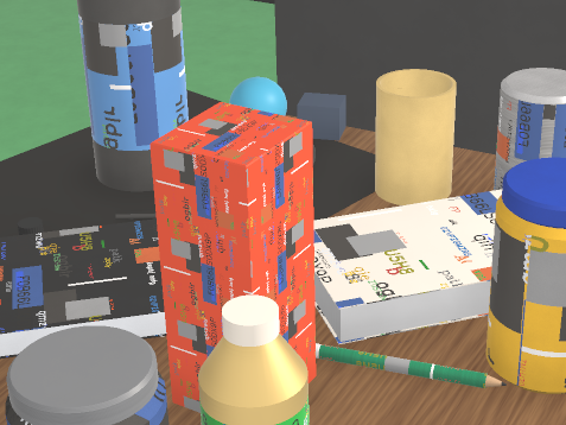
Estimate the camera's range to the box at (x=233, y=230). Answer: 25.8 inches
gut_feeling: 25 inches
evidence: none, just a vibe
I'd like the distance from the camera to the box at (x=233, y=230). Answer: 25.8 inches
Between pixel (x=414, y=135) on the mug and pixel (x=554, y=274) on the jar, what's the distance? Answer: 11.1 inches
